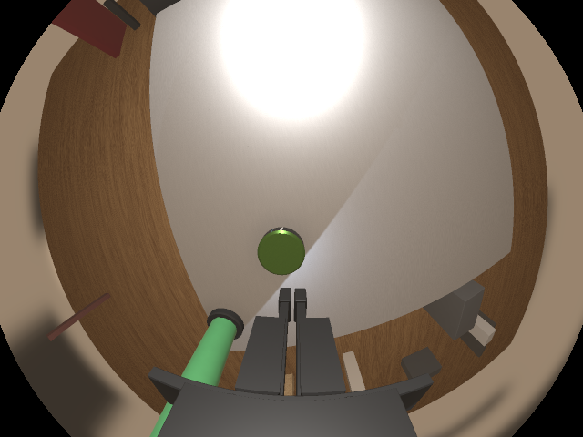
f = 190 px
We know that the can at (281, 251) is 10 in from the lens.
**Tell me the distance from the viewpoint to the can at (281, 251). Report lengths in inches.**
10 in.

